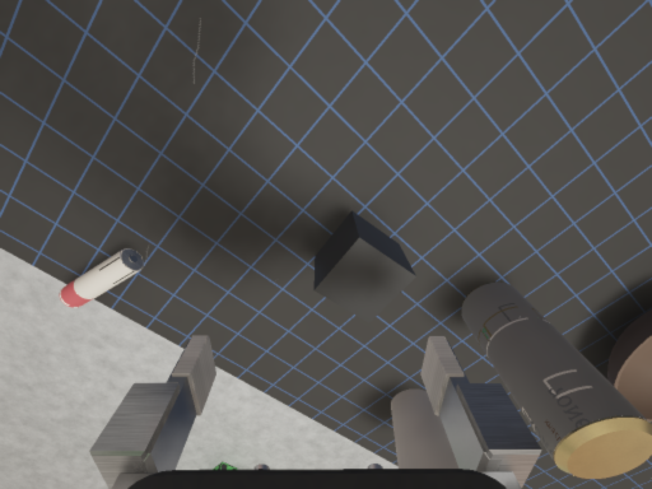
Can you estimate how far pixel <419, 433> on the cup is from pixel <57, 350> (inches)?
60.5 inches.
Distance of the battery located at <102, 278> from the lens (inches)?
9.5 inches.
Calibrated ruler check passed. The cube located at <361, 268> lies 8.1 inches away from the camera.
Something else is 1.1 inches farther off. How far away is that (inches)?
9.2 inches.
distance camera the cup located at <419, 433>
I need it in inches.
11.3 inches.
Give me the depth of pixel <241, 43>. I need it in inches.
7.5 inches.
